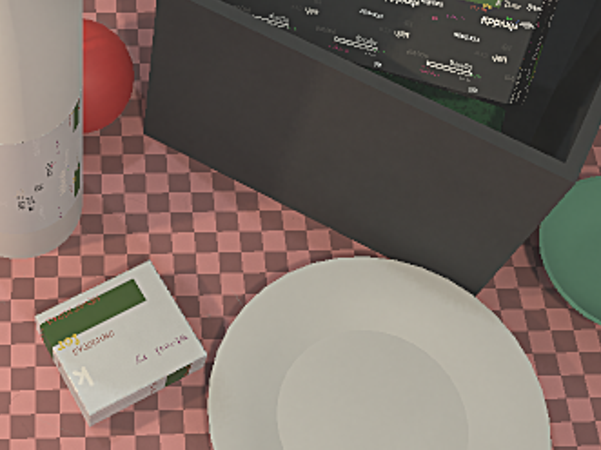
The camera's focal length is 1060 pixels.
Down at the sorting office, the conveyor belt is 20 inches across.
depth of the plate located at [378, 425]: 27.5 inches
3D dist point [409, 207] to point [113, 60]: 8.7 inches
